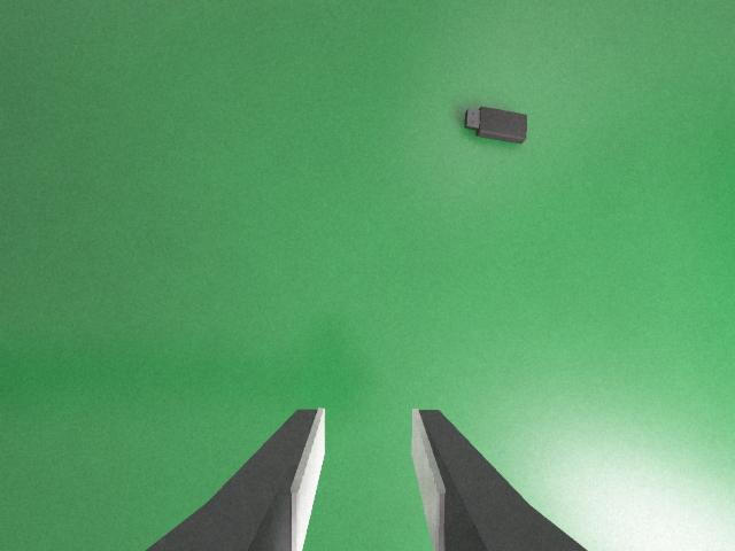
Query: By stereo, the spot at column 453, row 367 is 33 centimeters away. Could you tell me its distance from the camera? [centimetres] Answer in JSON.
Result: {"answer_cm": 33}
